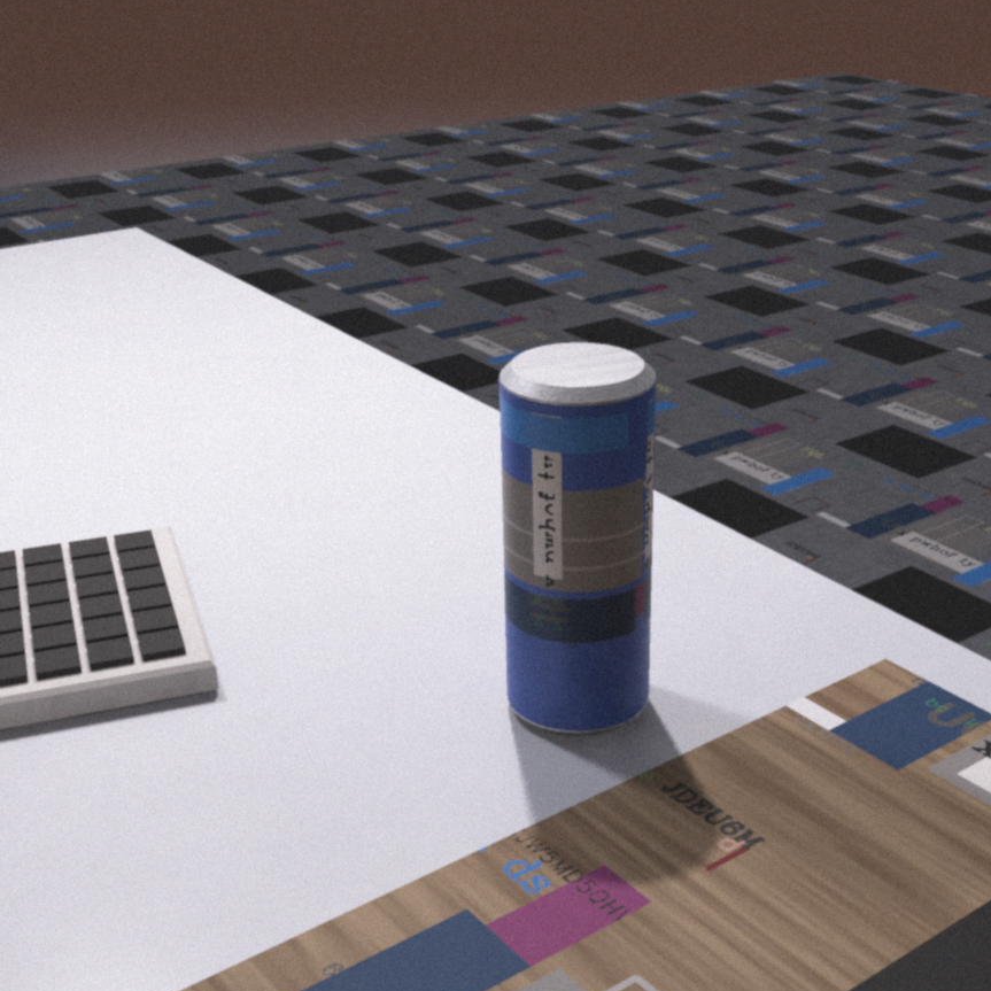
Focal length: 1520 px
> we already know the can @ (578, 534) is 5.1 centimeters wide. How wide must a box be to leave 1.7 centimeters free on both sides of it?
8.5 centimeters.
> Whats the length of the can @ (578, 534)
13.8 centimeters.
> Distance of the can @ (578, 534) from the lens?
50.8 centimeters.
